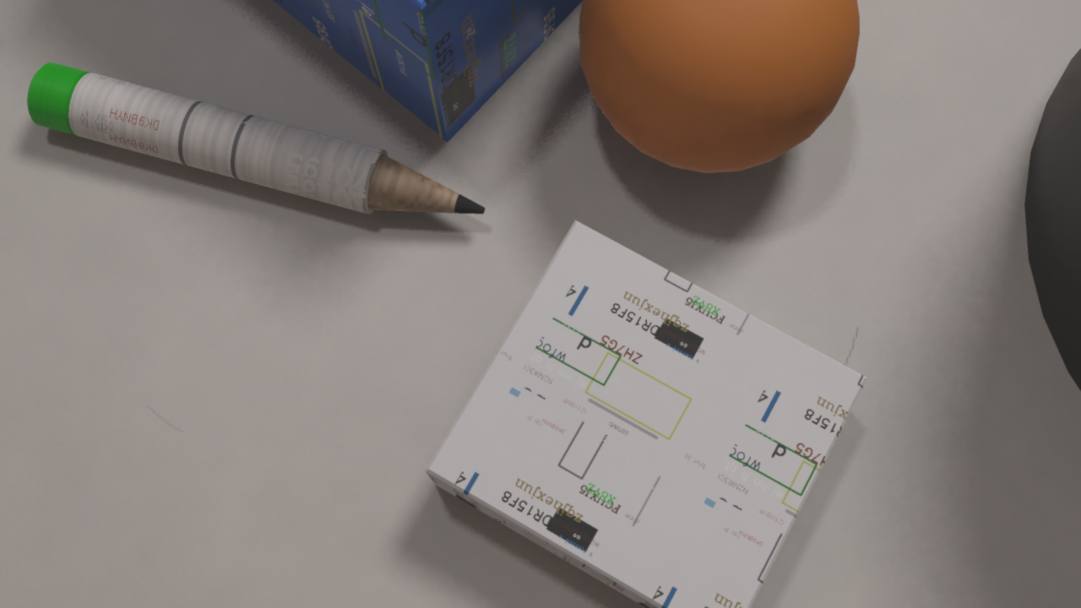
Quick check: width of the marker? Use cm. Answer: Approximately 1.8 centimetres
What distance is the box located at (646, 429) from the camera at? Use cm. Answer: Approximately 30 centimetres
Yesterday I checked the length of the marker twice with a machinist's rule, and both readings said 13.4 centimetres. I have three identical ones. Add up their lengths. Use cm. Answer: 40.2 centimetres
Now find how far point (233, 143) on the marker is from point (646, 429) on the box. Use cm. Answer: Approximately 14 centimetres
